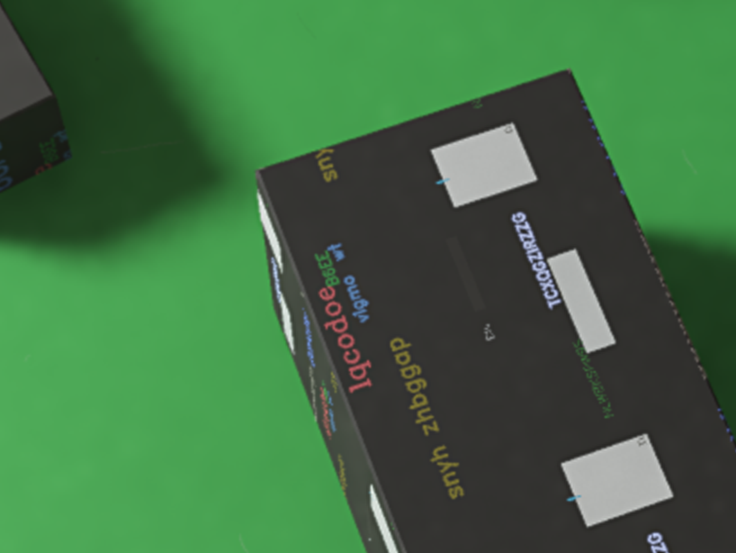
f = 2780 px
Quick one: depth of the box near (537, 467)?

Around 65.6 cm.

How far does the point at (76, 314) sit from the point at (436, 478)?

Around 15.3 cm.

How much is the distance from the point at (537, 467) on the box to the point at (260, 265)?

Around 14.5 cm.

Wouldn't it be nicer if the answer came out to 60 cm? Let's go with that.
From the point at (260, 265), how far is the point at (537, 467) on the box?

Around 14.5 cm.

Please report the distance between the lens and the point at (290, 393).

Around 75.7 cm.

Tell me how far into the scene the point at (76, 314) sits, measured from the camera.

Around 76.8 cm.

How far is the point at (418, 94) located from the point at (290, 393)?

Around 9.9 cm.

